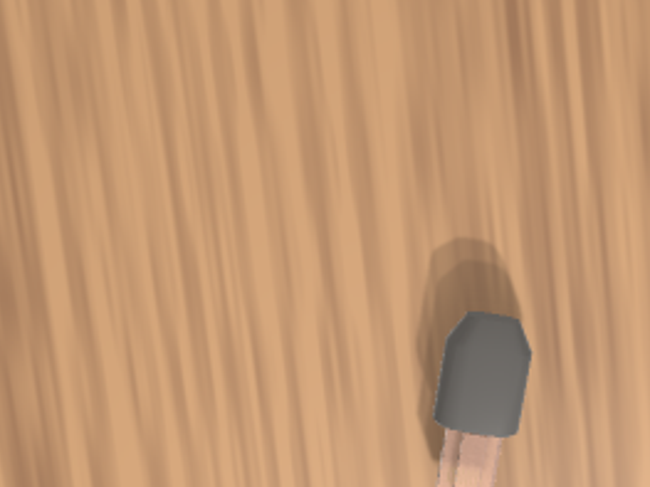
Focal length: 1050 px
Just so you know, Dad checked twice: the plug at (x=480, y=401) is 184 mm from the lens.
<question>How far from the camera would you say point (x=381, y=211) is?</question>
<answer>191 mm</answer>
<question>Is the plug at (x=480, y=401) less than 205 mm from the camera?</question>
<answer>yes</answer>
